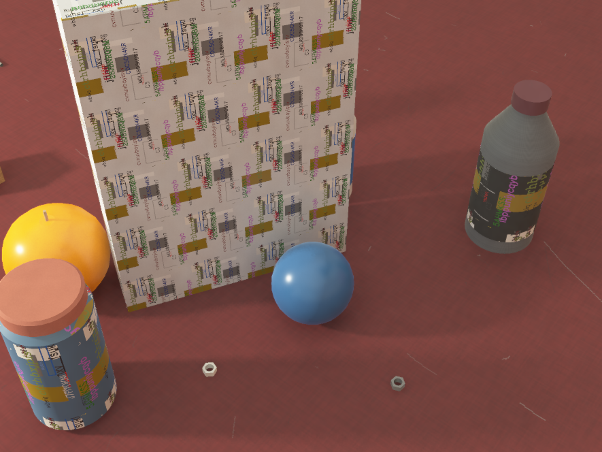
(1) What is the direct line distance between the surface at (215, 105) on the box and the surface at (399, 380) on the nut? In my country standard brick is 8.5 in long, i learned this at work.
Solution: 9.9 in
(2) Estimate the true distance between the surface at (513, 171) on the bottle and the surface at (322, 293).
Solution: 7.4 in
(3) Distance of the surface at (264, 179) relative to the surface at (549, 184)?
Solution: 12.4 in
